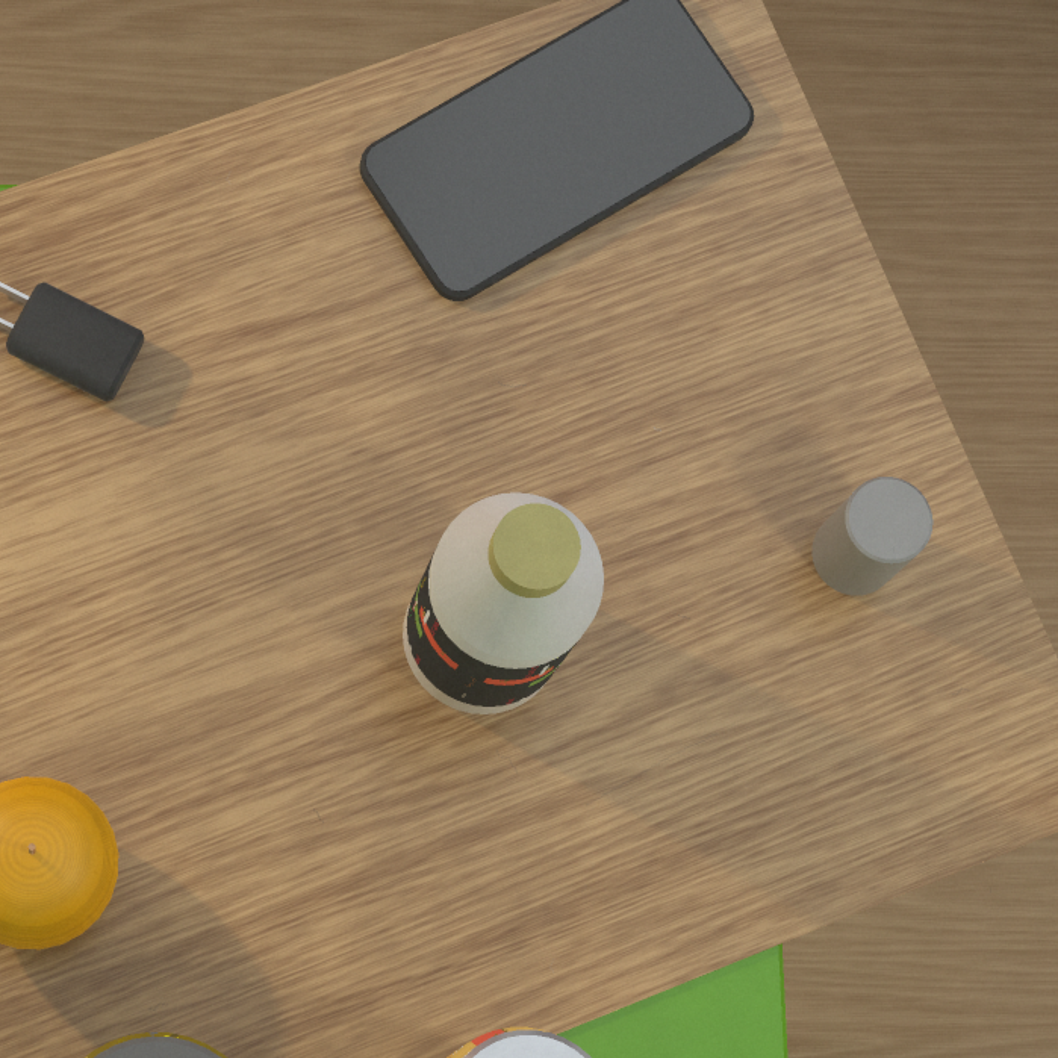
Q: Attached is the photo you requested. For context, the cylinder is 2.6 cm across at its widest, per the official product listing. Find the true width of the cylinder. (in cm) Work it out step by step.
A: Physical size = 2.6 cm (as stated)
No estimate is needed, so the answer is 2.6 cm.
